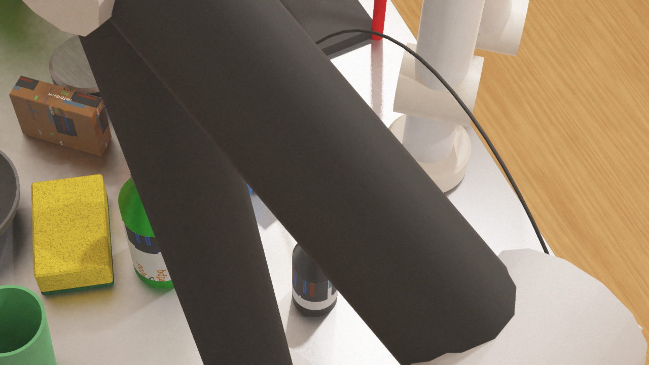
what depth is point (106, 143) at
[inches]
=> 45.5 inches
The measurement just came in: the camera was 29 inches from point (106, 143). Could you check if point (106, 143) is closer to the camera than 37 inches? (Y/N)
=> Y
